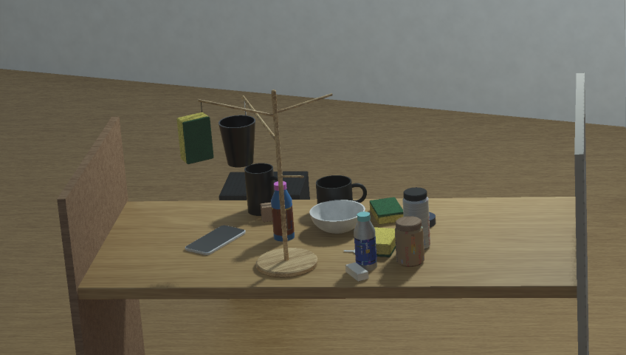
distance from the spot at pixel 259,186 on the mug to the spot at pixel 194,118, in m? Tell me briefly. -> Roughly 0.57 m in a straight line.
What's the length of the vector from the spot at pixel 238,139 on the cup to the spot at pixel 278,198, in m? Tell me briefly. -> Somewhere around 0.22 m.
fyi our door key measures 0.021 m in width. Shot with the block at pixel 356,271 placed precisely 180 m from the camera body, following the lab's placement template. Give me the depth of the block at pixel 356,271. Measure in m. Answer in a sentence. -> It looks closer to 4.49 m, so I'd double-check that 180 m.
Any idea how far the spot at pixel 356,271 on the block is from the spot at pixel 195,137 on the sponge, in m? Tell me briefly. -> Around 0.5 m.
